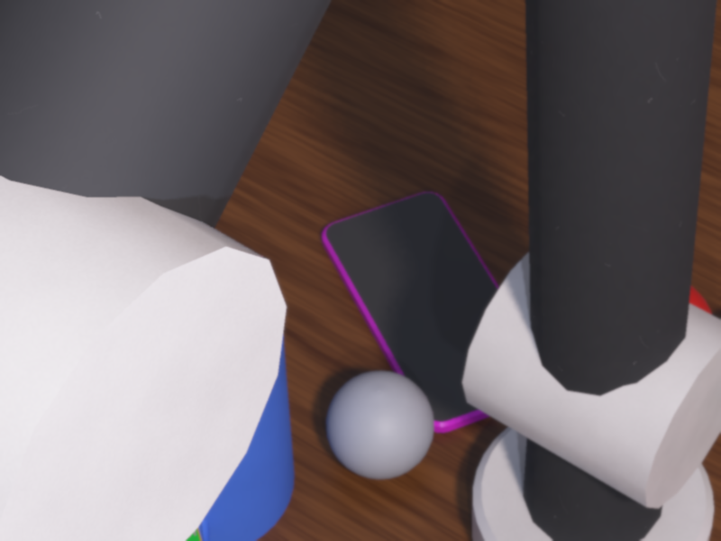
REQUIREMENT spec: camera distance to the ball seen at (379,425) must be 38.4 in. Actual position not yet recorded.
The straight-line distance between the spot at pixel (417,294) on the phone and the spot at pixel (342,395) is 4.3 in.
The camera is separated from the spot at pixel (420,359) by 42.9 in.
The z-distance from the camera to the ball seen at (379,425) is 39.8 in.
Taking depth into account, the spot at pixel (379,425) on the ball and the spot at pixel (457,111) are 10.6 in apart.
